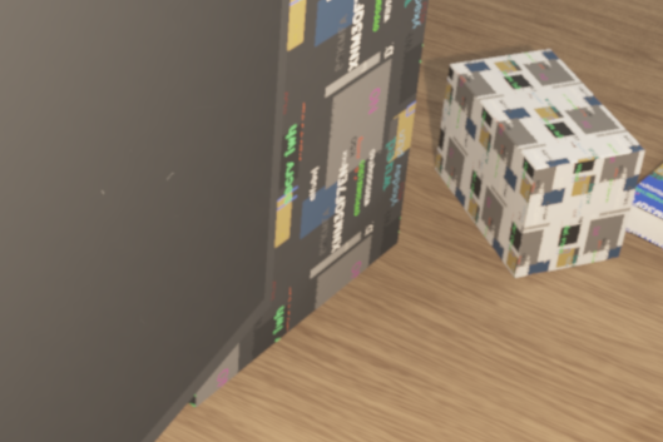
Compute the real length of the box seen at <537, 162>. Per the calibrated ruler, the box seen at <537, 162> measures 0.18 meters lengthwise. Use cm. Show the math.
Real span: about 18.0 cm (from the question)
No estimate is needed, so the answer is 18.0 cm.
